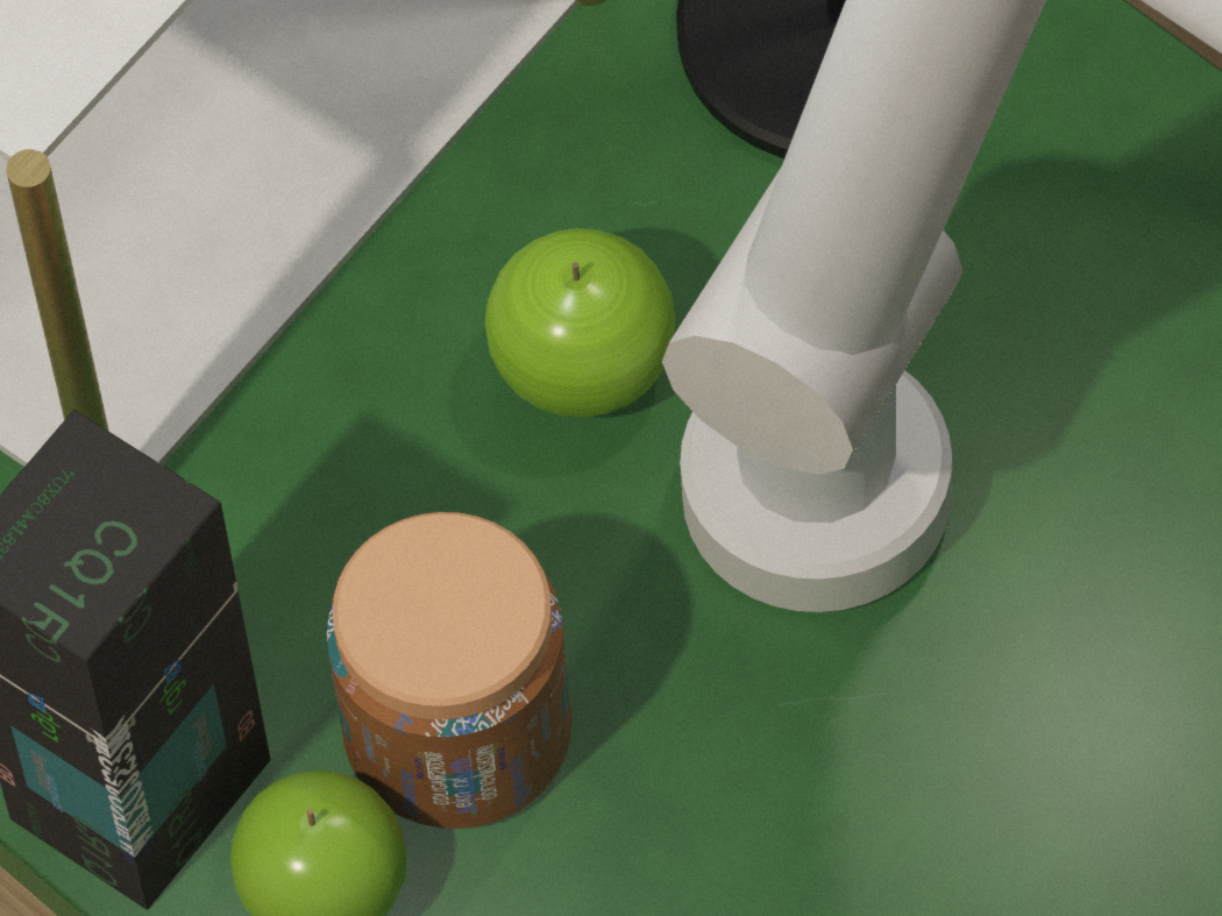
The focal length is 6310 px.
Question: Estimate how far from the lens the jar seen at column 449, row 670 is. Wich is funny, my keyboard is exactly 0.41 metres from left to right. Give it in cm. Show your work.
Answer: True span ~ 8.5 cm
Edges: (335, 684), (564, 655)
Span in pixels = sqrt((564 - 335)**2 + (684 - 655)**2) = 231 px
Depth = focal length * true span / span in pixels = 6310 * 8.5 / 231 = 232.2 cm
